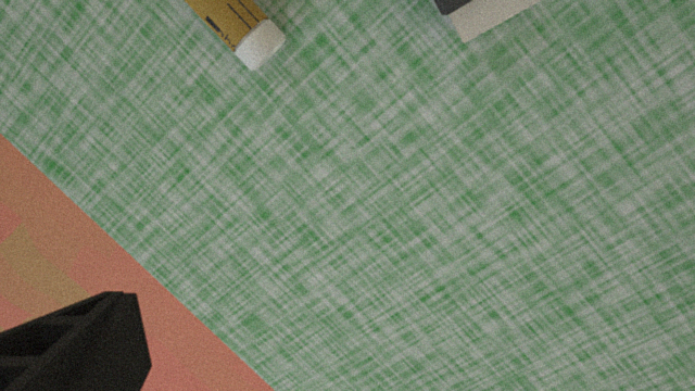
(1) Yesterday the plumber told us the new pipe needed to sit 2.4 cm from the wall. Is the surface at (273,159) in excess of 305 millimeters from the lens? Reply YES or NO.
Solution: NO
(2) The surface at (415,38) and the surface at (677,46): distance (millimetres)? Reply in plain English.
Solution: The Euclidean distance from the surface at (415,38) to the surface at (677,46) measures 76 millimeters.
